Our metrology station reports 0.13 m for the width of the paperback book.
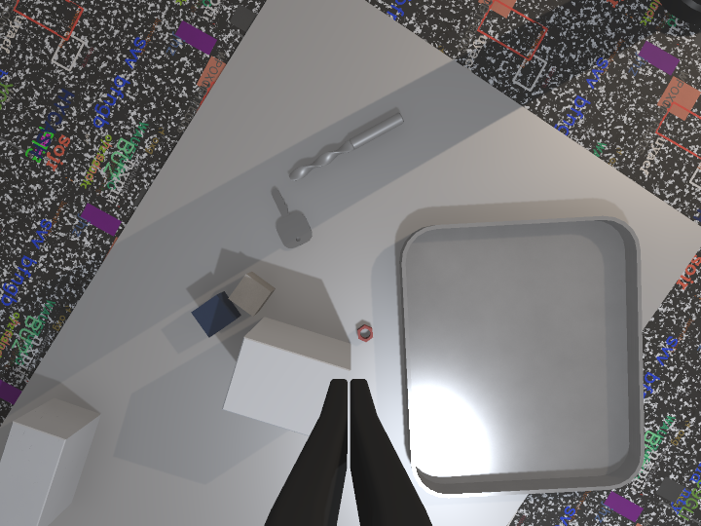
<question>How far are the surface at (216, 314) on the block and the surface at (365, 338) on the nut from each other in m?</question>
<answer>0.13 m.</answer>
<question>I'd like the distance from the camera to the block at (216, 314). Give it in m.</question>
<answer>0.42 m.</answer>
